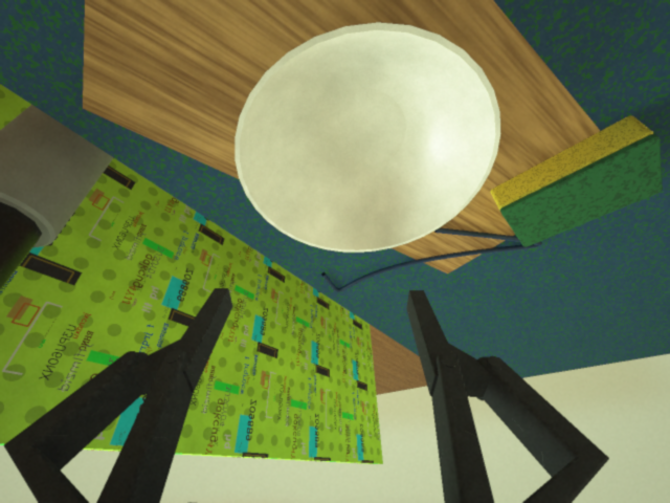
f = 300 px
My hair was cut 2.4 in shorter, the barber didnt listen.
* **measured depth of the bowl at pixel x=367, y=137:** 9.6 in
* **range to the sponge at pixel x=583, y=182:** 9.8 in
